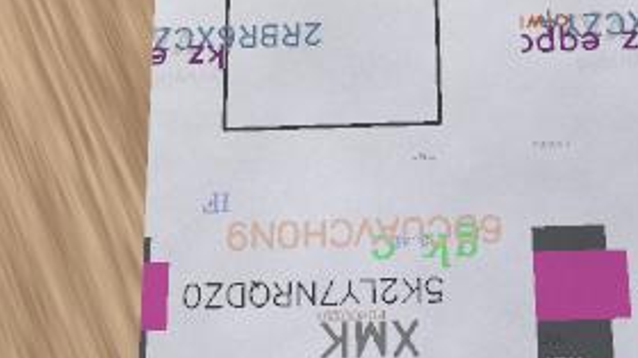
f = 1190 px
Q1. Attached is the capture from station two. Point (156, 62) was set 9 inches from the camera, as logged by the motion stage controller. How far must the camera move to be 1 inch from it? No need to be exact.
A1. 8 inches

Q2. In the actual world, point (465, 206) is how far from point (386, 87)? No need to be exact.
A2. 1 inch

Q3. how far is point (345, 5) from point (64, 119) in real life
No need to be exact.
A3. 2 inches

